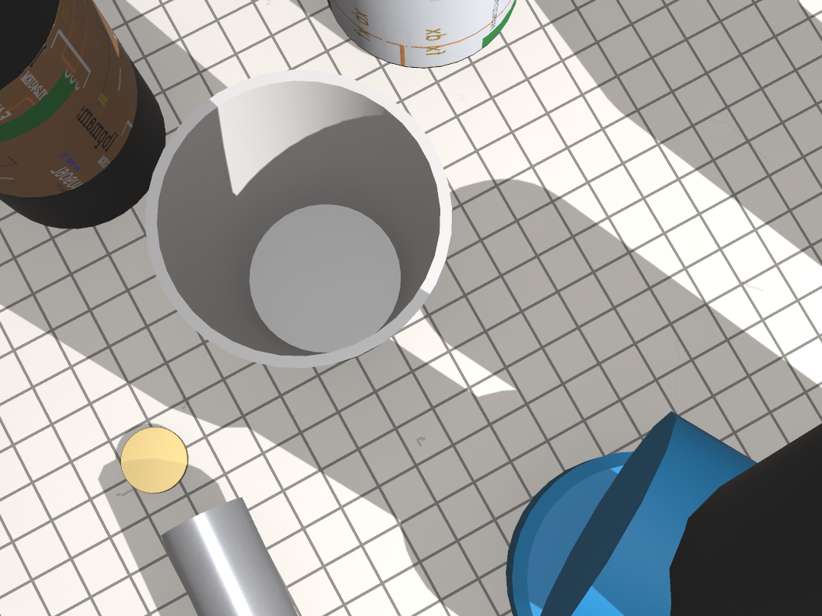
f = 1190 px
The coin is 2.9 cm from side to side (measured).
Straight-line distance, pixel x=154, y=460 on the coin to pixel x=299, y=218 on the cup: 12.4 cm.
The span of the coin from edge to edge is 2.9 cm.
